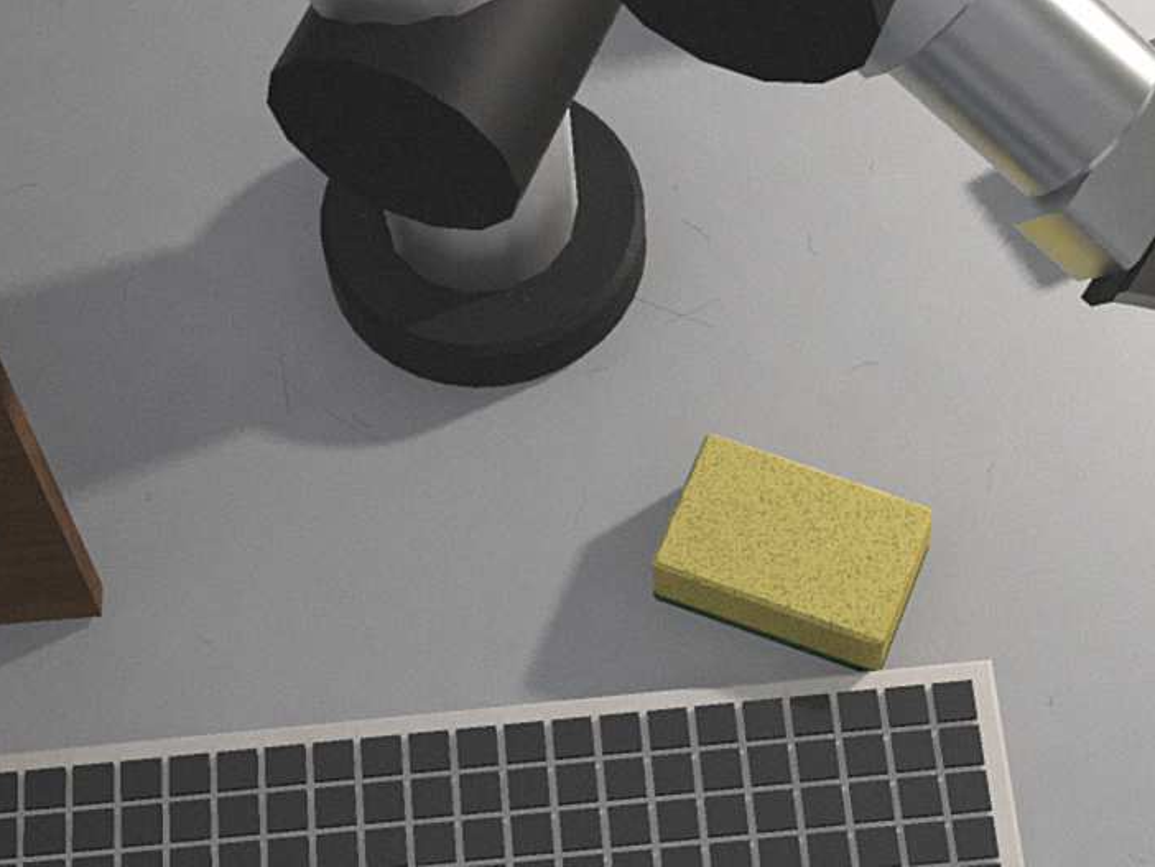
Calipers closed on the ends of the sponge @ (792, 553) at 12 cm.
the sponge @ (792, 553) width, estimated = 8 cm
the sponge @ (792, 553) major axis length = 12 cm
